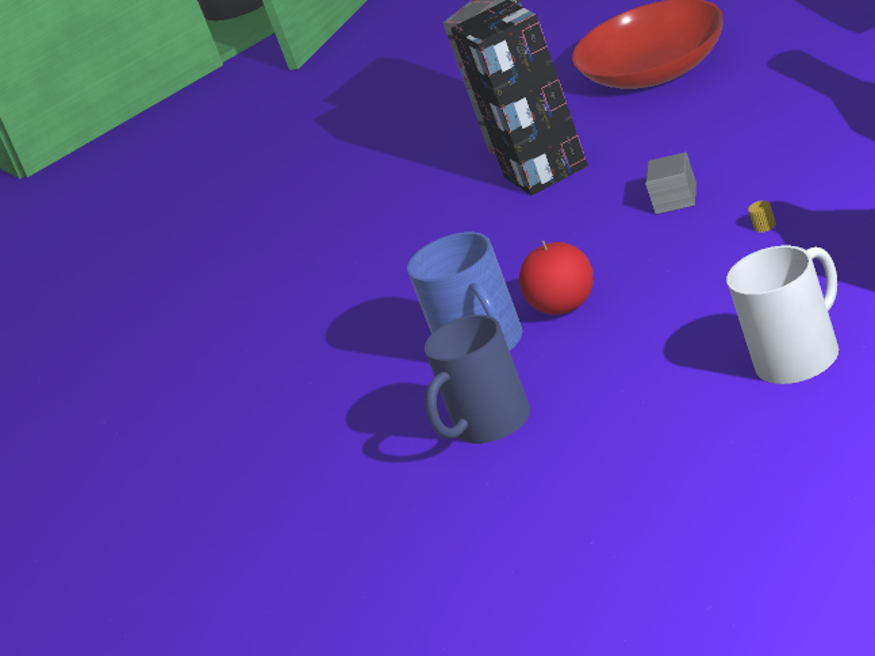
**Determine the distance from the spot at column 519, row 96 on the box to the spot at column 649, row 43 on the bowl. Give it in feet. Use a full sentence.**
The vector from the spot at column 519, row 96 on the box to the spot at column 649, row 43 on the bowl has a length of 1 ft.

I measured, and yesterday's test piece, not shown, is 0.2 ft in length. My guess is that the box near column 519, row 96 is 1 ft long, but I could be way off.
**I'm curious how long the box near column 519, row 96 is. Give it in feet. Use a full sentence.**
The overall length of the box near column 519, row 96 works out to 0.7 ft.

